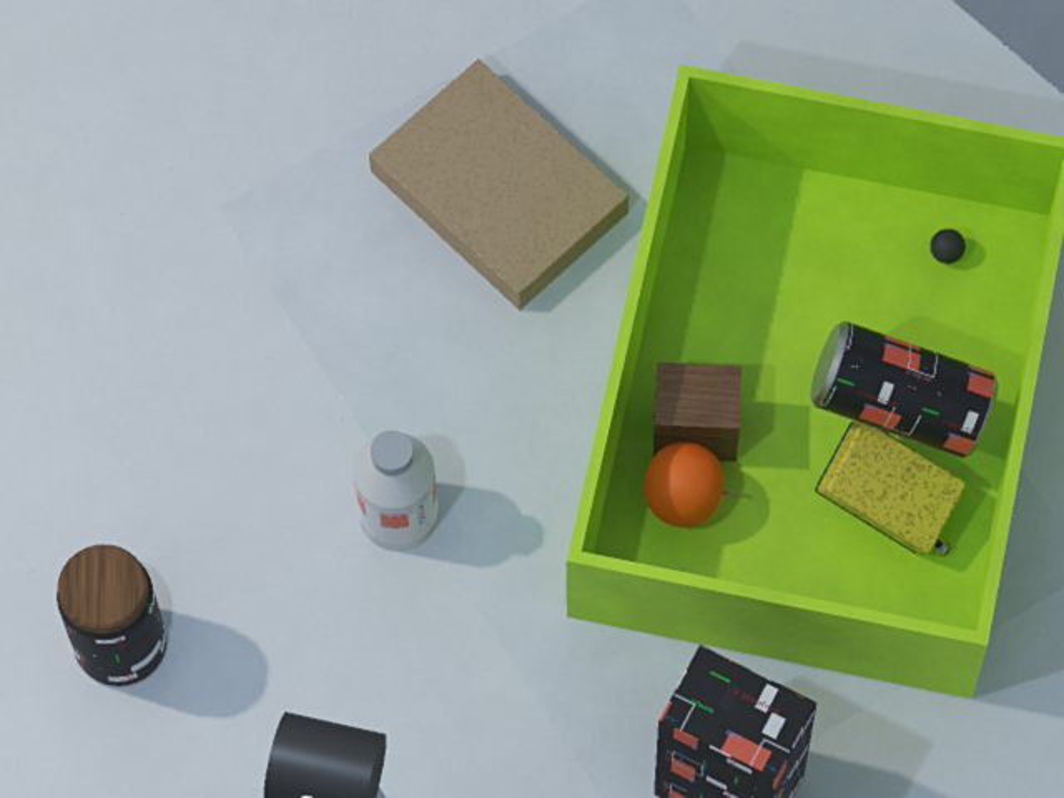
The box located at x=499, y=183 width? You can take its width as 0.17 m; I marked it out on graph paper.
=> 0.17 m.
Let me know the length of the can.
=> Approximately 0.13 m.
